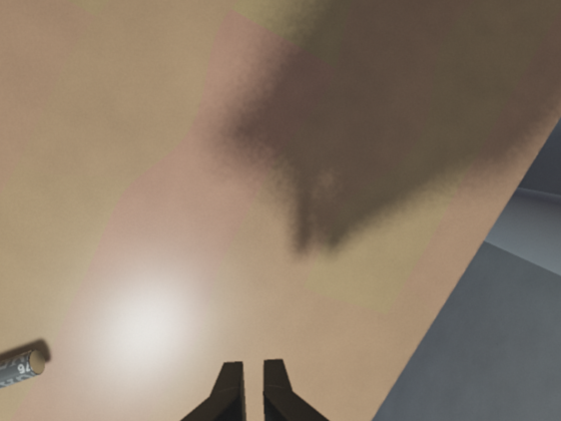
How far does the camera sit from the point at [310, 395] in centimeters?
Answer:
The camera sees the point at [310, 395] at a depth of 19.1cm.
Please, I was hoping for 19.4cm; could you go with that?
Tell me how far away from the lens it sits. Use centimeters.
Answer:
Measured from the camera, the point at [310, 395] is 19.1cm away.
